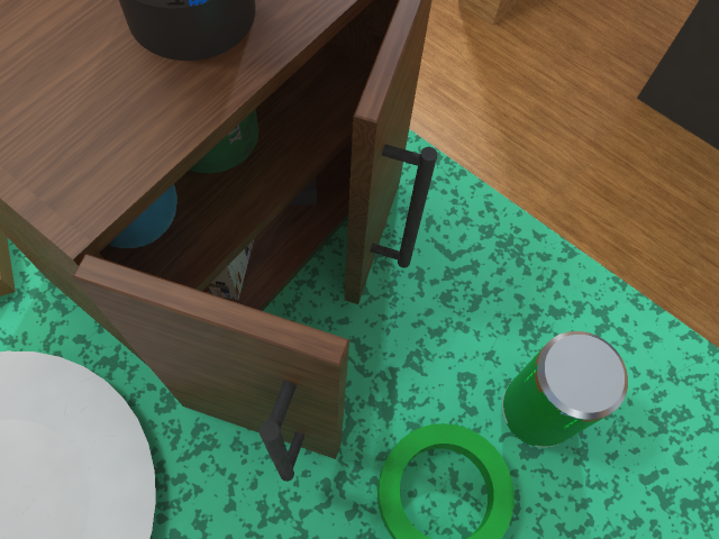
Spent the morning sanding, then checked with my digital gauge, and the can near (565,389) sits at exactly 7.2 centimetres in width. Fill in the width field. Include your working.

True span ~ 7.2 cm, as given
So the width is 7.2 cm.
